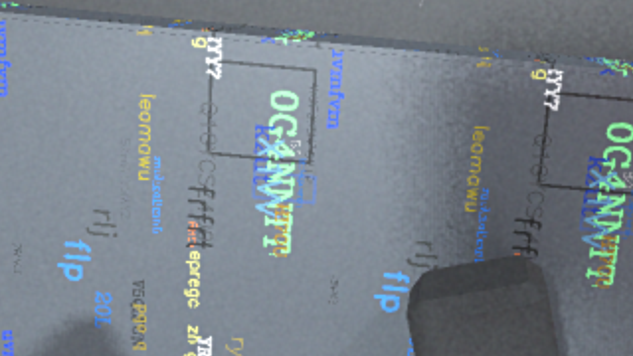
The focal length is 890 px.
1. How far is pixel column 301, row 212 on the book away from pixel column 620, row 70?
~6.4 cm.
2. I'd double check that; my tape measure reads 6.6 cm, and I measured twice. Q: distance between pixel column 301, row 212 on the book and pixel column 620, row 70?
6.6 cm.
